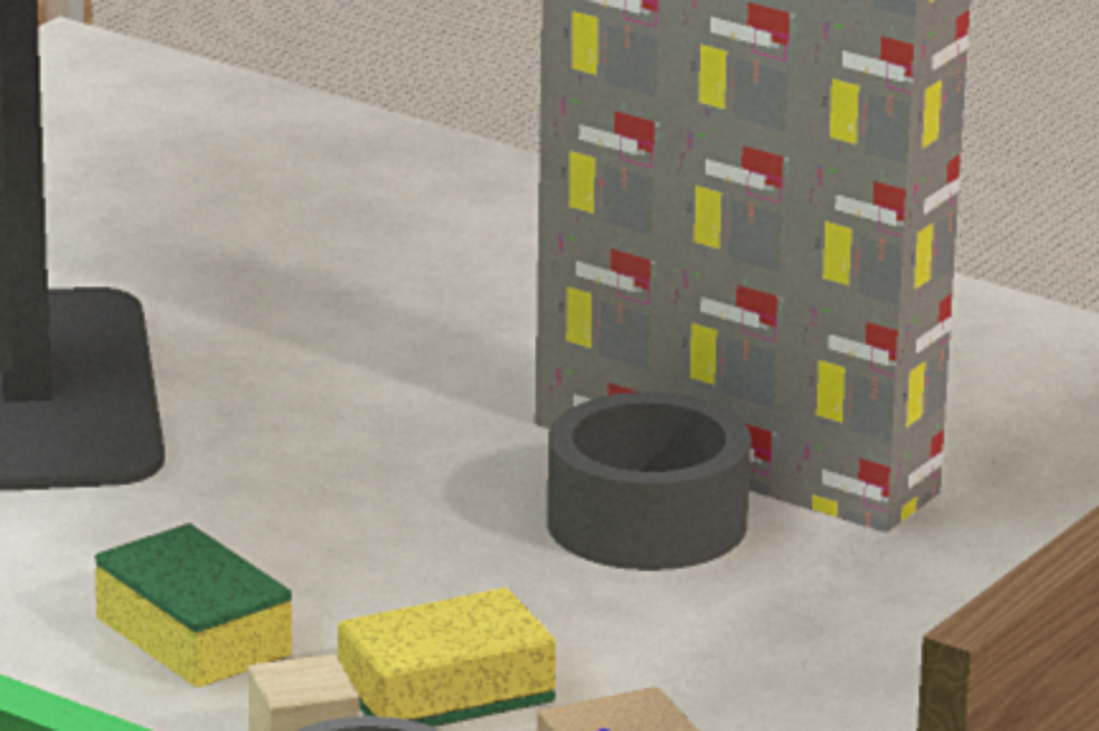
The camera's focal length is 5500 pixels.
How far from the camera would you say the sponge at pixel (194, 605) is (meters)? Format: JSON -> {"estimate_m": 2.6}
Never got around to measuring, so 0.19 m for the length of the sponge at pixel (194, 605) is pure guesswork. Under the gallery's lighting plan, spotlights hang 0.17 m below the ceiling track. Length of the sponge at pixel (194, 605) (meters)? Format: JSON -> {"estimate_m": 0.1}
